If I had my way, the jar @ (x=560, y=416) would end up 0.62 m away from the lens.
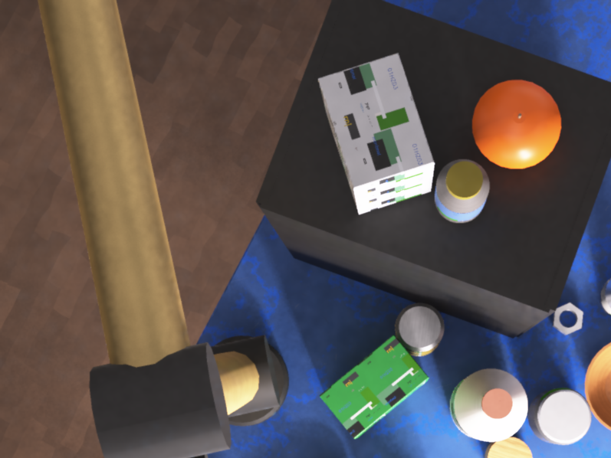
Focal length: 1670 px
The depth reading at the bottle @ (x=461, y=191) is 1.36 m.
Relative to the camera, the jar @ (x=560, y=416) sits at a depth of 1.81 m.
